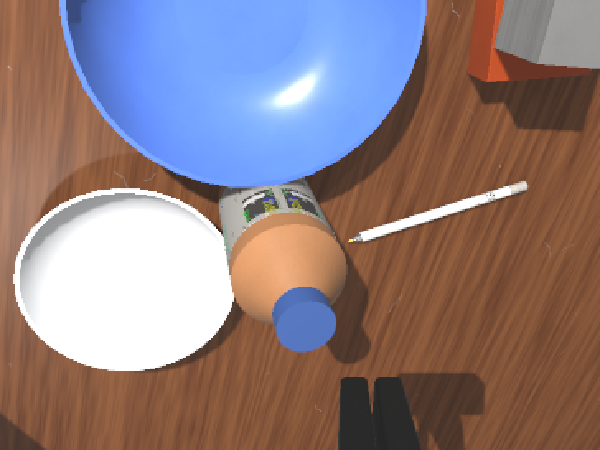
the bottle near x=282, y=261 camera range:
11.9 inches
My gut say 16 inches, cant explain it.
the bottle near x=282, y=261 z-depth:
11.9 inches
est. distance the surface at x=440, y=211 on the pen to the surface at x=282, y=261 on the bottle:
7.3 inches
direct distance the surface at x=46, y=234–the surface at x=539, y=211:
14.5 inches
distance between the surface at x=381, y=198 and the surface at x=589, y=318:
9.7 inches
